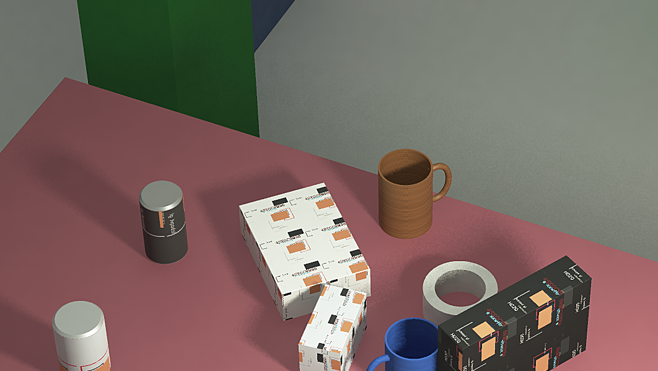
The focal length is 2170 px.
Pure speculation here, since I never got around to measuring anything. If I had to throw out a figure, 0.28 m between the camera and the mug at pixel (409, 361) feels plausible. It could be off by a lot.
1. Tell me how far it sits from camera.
The depth of the mug at pixel (409, 361) is 3.05 m.
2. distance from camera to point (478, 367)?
The z-distance from the camera to point (478, 367) is 3.03 m.
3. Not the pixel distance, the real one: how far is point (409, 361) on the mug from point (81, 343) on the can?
The direct distance between point (409, 361) on the mug and point (81, 343) on the can works out to 0.47 m.
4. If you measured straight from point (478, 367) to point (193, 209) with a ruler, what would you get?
Straight-line distance, point (478, 367) to point (193, 209): 0.61 m.
